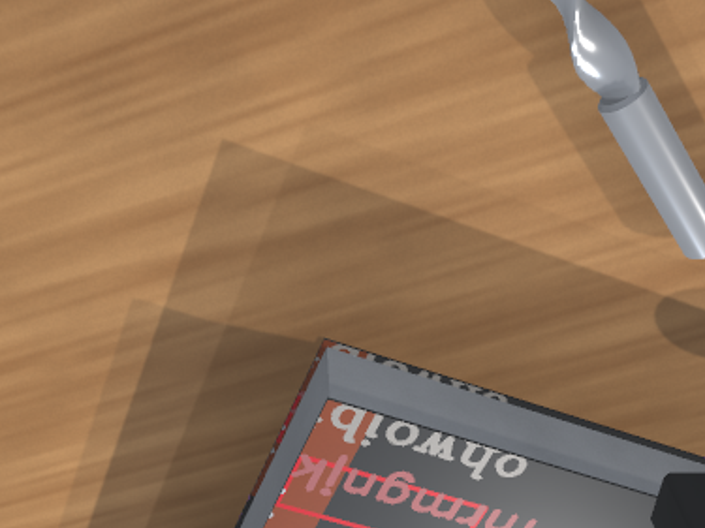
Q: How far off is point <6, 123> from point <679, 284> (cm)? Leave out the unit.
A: 17.5
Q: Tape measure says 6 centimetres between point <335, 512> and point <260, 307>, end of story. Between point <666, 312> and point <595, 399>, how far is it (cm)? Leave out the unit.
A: 3.3
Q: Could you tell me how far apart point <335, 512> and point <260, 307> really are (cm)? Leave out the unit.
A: 6
